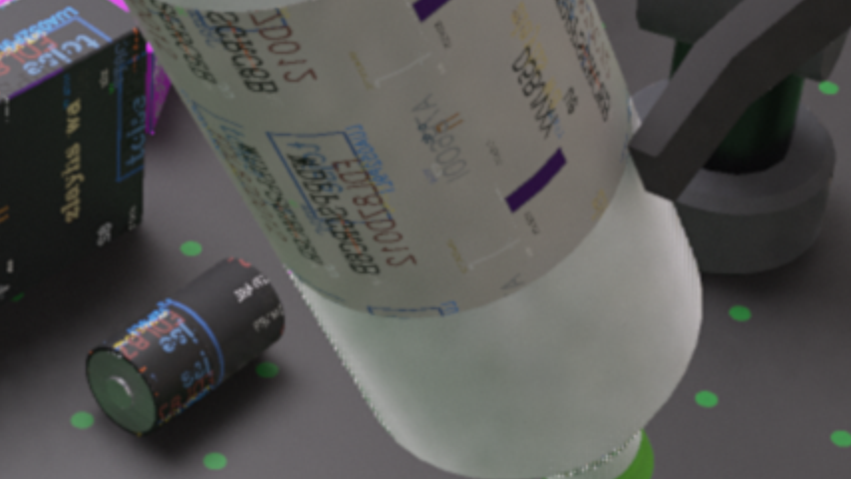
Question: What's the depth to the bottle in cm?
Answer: Close to 56.3 centimeters.

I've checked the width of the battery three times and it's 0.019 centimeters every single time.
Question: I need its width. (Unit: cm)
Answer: Roughly 3.2 centimeters. The 0.019 centimeters figure must have the wrong number or unit.

